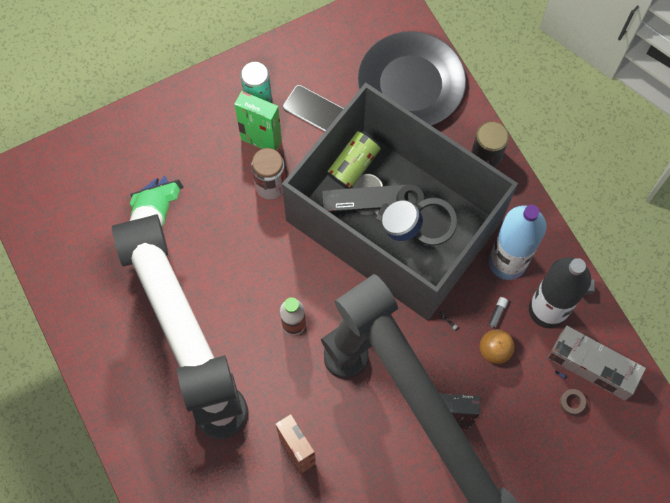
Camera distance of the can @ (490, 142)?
2.43 meters
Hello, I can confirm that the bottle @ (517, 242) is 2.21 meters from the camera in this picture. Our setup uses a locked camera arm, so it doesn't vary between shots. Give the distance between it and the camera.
2.21 meters
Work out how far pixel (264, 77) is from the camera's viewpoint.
2.46 meters
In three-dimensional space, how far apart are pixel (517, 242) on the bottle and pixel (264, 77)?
0.7 meters
